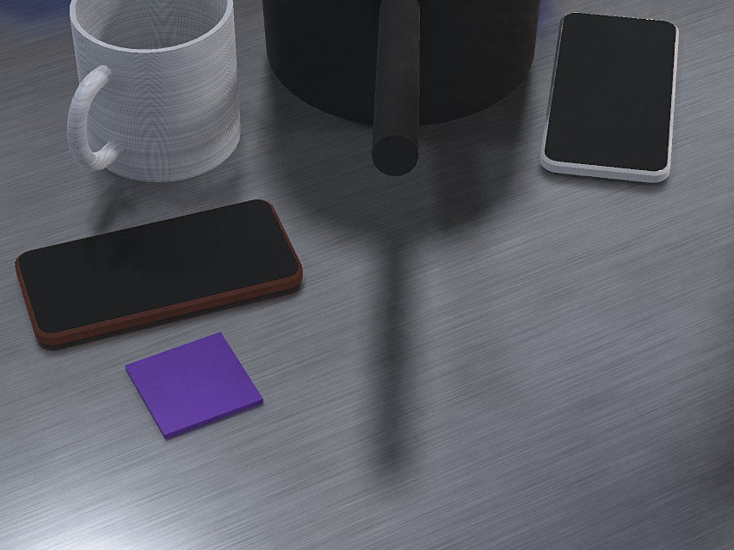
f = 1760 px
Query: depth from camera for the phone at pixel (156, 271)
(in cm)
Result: 91.9
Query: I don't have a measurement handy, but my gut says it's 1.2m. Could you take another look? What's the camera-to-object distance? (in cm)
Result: 91.9
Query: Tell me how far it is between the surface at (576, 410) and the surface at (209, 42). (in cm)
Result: 27.8
